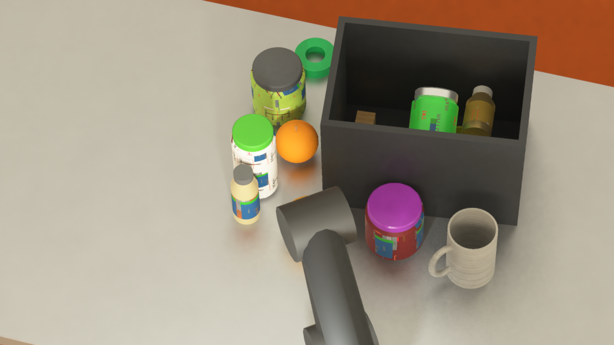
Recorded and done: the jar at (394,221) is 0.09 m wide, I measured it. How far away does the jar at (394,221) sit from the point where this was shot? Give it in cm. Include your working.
True size = 9.0 cm (as stated)
Edge pixels: (365, 221), (423, 221)
Size in the image = 423 - 365 = 58 px
Focal length ≈ 2210 px
Depth = focal length * true size / size in the image = 2210 * 9.0 / 58 = 342.9 cm
